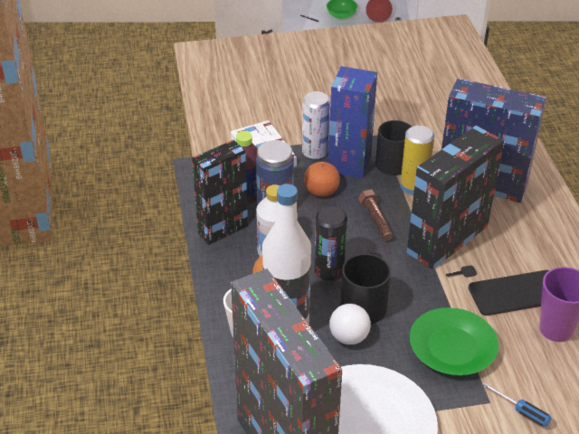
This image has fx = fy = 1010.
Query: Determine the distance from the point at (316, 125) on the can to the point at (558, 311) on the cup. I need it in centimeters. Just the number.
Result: 60
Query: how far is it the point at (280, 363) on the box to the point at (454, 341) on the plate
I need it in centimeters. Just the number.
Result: 49
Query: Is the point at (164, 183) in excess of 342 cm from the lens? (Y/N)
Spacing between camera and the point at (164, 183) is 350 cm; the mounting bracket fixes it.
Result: Y.
